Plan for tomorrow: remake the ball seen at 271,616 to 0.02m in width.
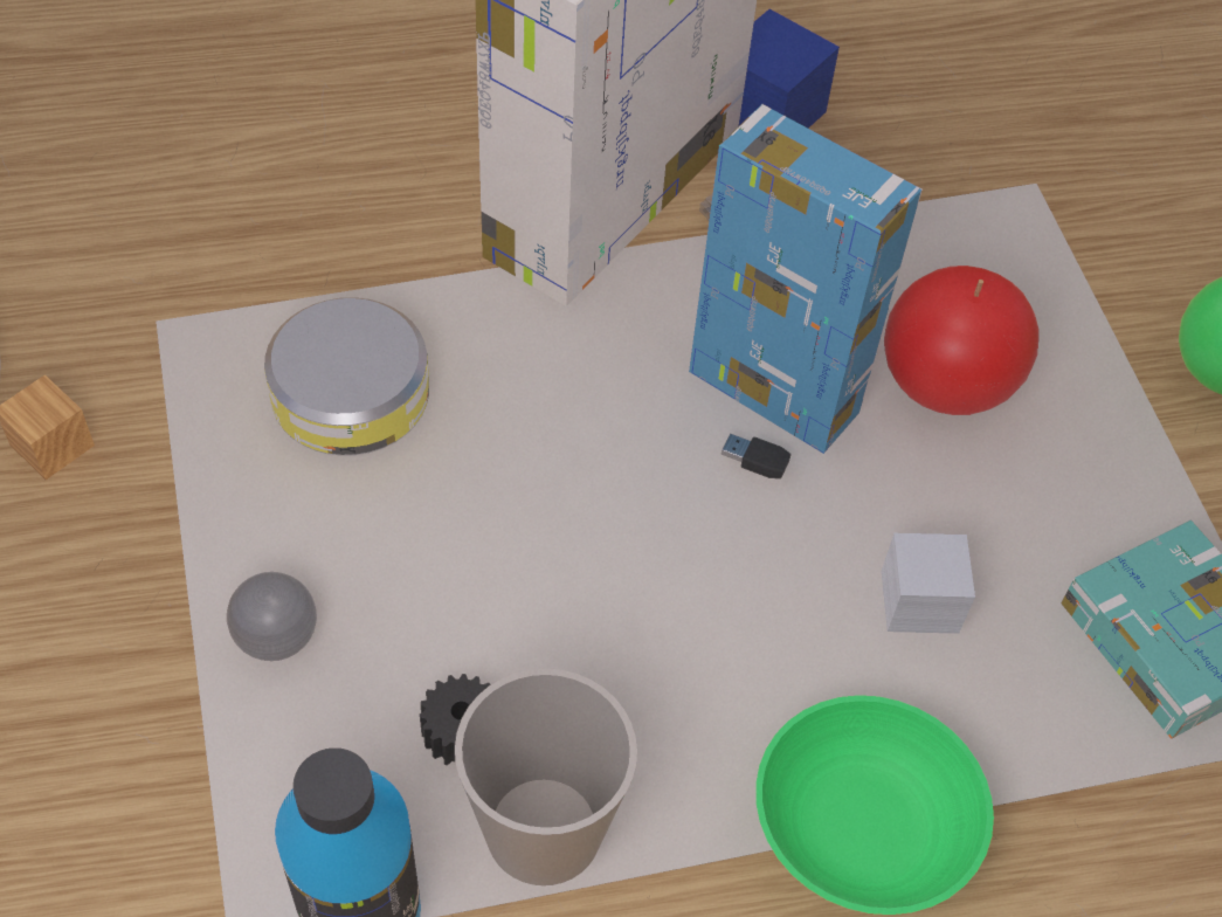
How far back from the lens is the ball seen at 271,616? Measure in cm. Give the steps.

Real size ≈ 4.1 cm
Edges: (227, 616), (316, 616)
Apparent size = 316 - 227 = 89 px
Focal length ≈ 1680 px
Distance from the camera = focal length · real size / apparent size = 1680 · 4.1 / 89 = 77.4 cm
